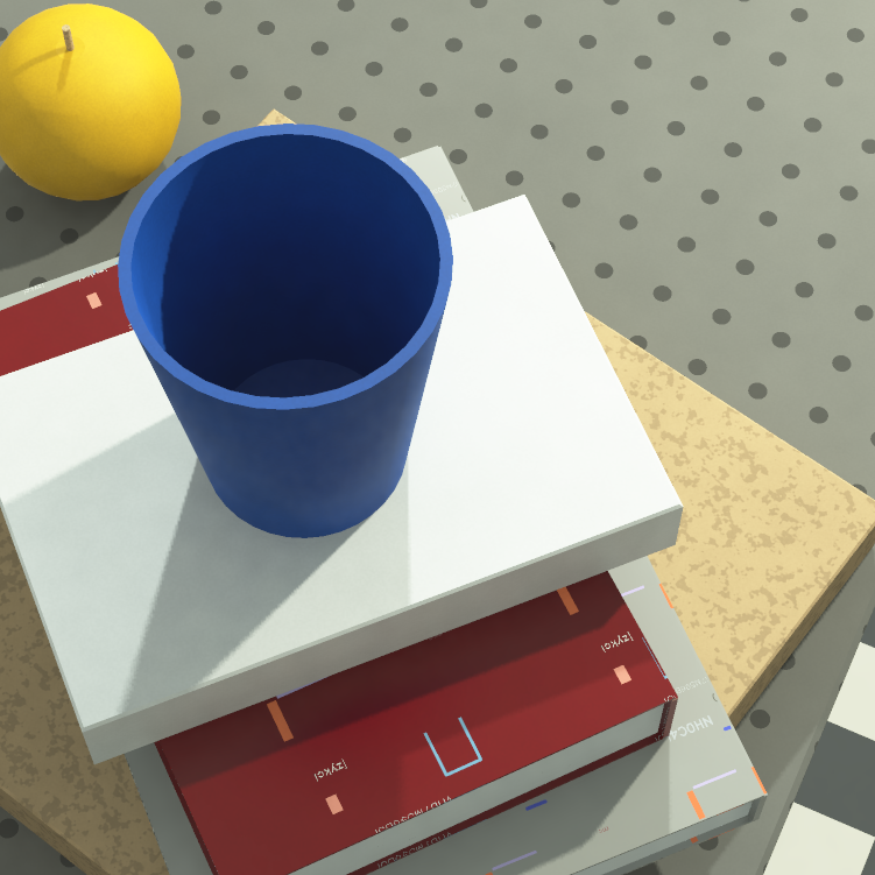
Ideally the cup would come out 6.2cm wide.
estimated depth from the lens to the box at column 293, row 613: 60.6cm
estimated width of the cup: 7.3cm
